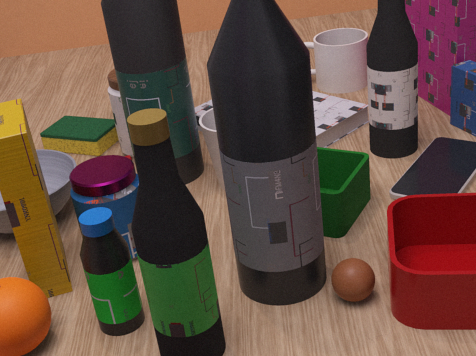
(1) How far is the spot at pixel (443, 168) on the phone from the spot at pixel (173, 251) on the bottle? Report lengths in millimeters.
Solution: 428 millimeters
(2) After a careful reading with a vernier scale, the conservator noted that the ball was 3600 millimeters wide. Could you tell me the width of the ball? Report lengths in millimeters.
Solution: It looks closer to 40 millimeters, so I'd double-check that 3600 millimeters.
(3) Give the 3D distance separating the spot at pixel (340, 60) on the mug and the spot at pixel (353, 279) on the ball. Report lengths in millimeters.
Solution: 516 millimeters
